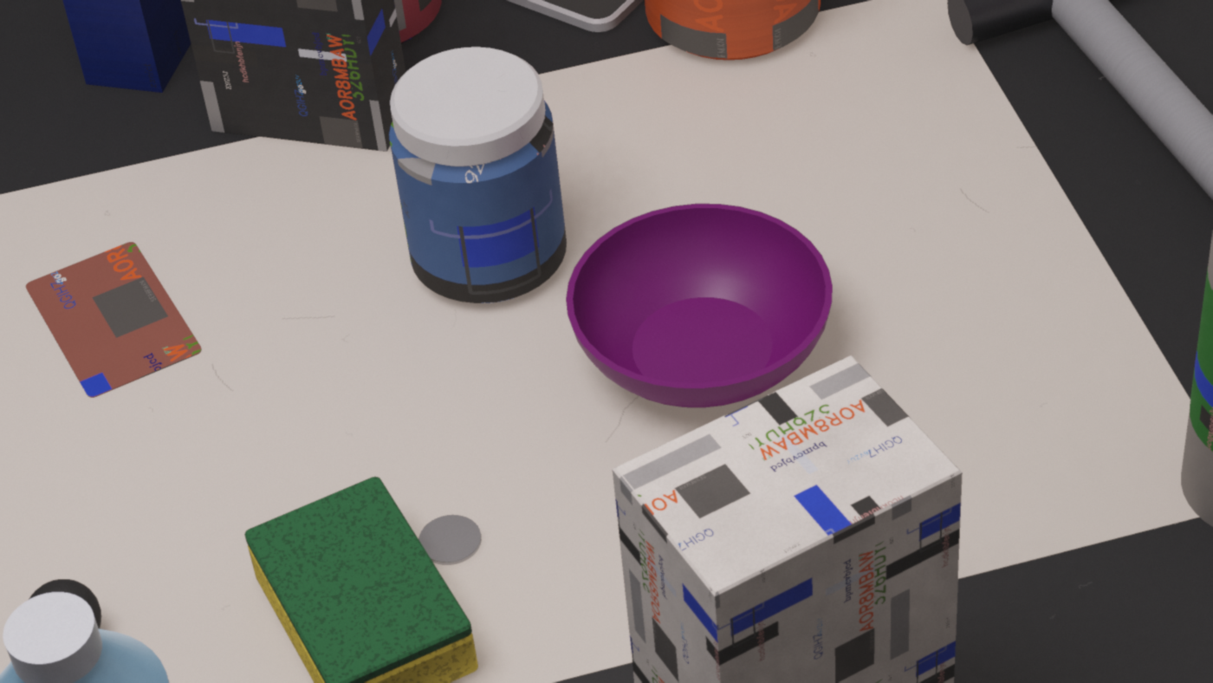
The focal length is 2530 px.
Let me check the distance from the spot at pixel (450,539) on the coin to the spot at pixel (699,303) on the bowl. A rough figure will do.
Approximately 16cm
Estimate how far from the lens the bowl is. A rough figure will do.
Approximately 111cm
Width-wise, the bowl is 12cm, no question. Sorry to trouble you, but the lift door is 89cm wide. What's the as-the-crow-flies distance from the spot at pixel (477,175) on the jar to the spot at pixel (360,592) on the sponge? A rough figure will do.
Approximately 21cm
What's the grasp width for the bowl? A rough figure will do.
12cm
